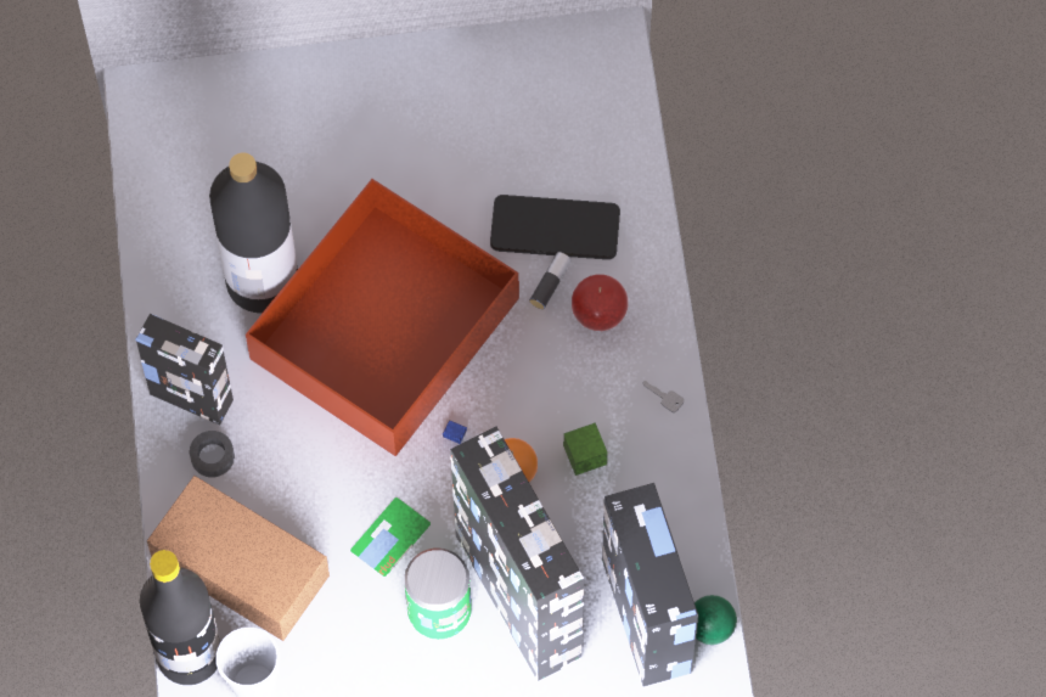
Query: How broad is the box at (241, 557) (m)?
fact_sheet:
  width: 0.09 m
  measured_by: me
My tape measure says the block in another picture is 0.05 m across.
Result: 0.09 m.
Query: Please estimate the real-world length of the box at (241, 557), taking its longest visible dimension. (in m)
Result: Approx. 0.16 m.
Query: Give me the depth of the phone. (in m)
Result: Approx. 3.67 m.
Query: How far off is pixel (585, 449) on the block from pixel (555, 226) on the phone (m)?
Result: Approx. 0.26 m.
